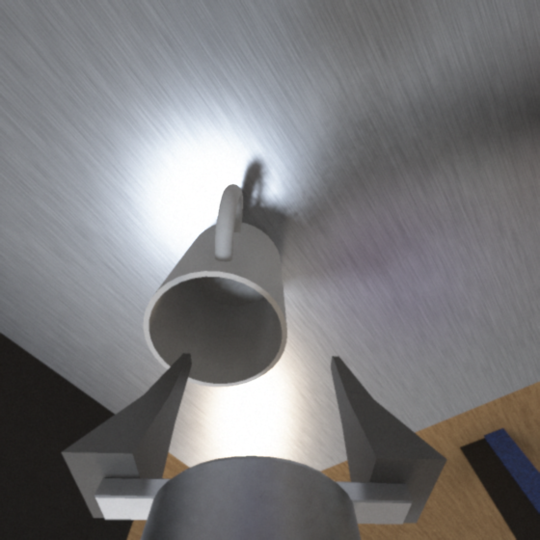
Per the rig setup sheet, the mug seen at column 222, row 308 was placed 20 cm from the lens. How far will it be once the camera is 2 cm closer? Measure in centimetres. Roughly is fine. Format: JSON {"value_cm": 18}
